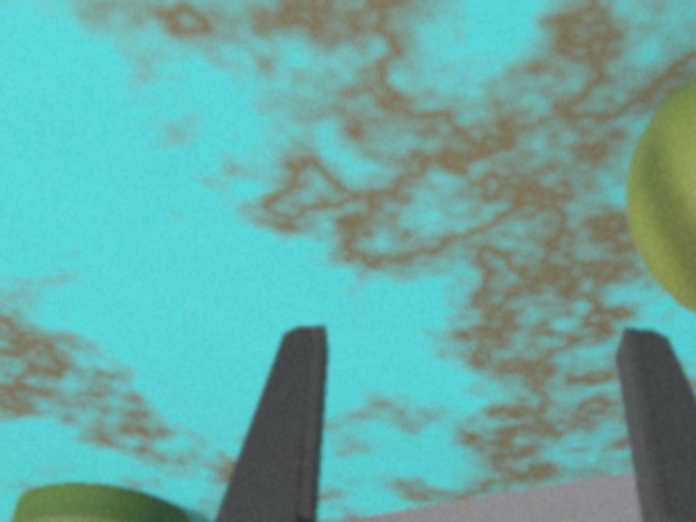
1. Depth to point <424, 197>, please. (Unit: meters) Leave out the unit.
0.272
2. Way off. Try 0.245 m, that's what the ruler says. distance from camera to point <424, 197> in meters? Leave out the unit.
0.245
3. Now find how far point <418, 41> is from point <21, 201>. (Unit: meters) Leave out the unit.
0.123
